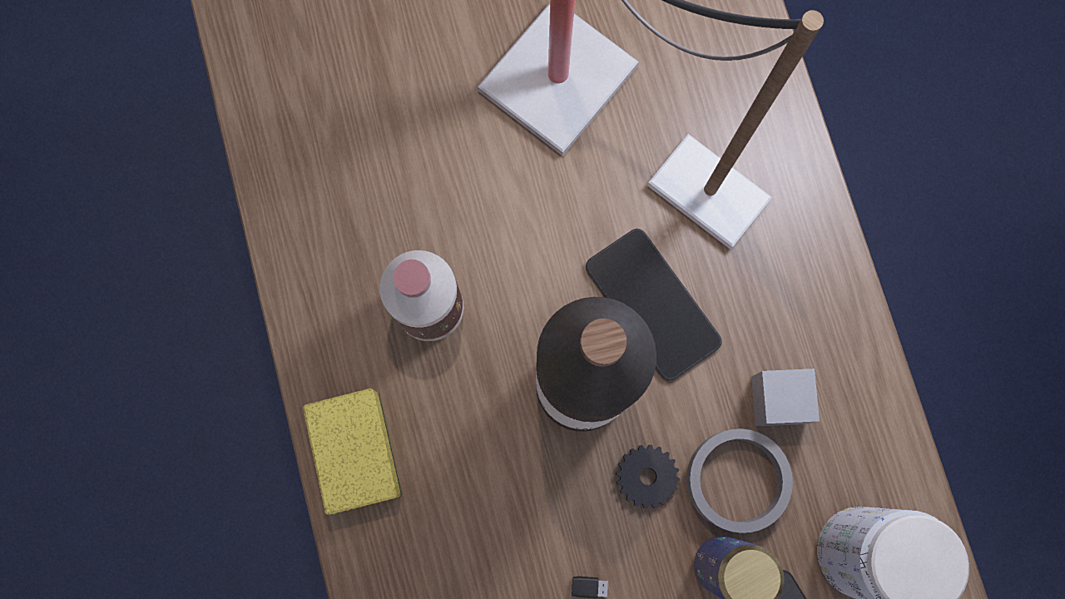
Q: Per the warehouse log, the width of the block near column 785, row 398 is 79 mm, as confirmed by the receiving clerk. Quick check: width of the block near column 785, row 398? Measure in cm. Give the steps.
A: True size = 7.9 cm (as stated)
So the width is 7.9 cm.
